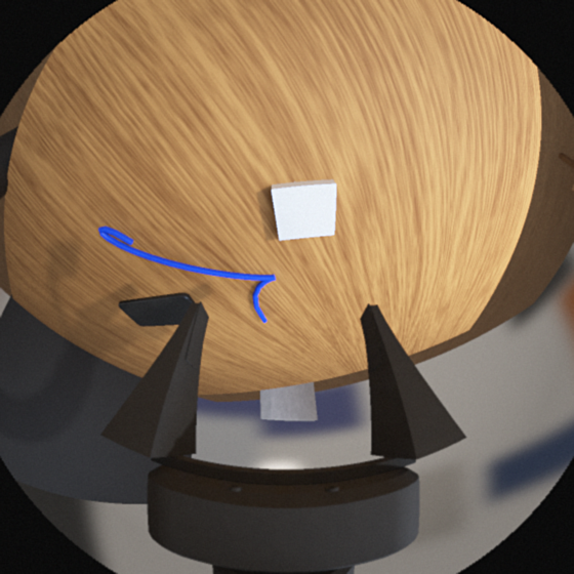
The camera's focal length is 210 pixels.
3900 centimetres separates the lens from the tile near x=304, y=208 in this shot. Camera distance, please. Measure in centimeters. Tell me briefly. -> I think there's been a mix-up: it looks like 15.8 centimetres, not 3900 centimetres.
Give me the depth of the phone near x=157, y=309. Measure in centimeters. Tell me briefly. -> It's about 25.5 centimetres away.
